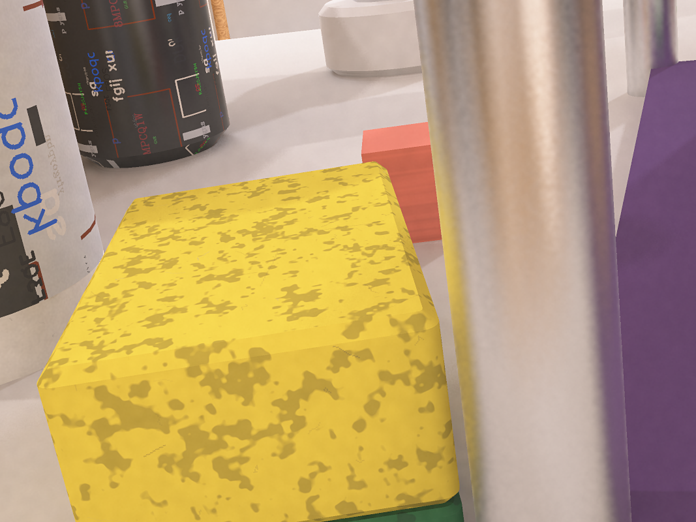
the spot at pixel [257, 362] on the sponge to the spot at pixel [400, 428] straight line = 2.2 cm
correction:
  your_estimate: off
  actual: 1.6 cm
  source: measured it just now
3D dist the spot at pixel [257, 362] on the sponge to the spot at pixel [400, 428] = 1.6 cm
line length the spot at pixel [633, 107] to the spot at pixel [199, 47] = 12.1 cm
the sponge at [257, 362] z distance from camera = 9.8 cm
